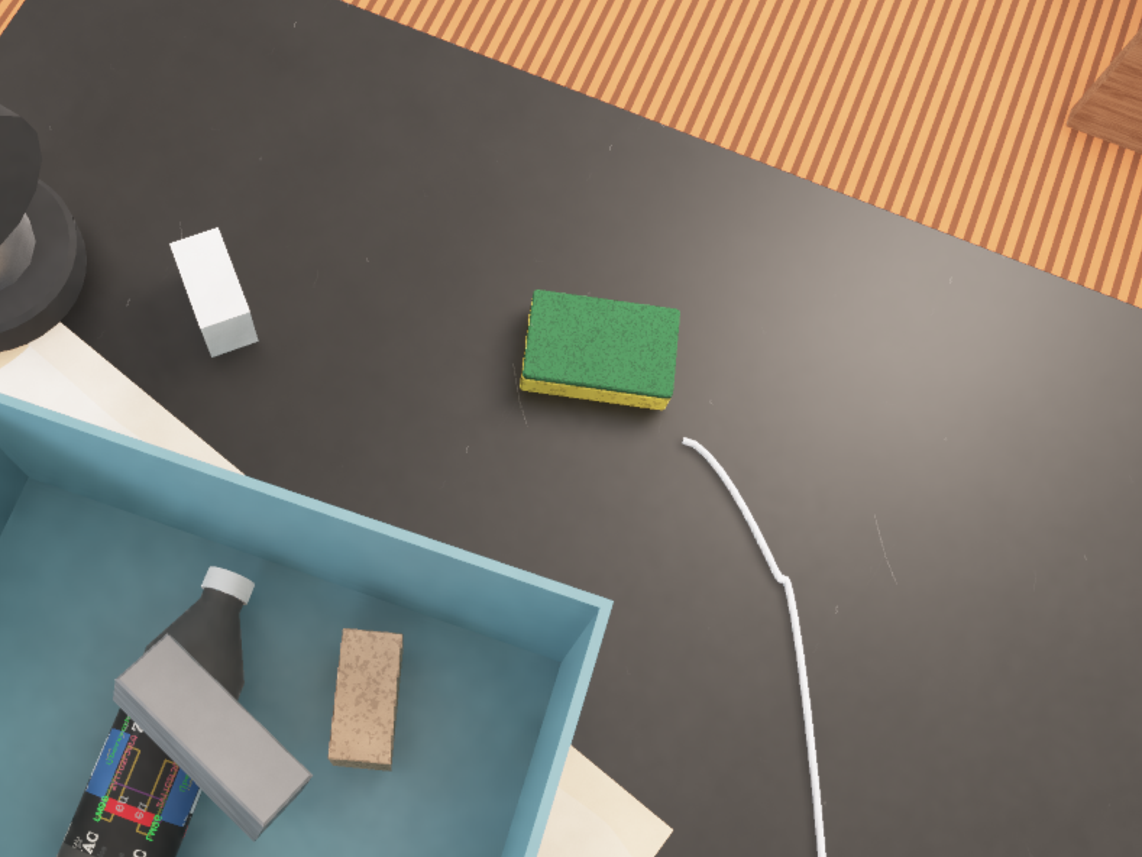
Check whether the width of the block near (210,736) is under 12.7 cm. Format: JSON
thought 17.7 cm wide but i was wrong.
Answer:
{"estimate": true}
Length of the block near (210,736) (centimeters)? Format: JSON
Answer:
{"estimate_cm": 11.2}
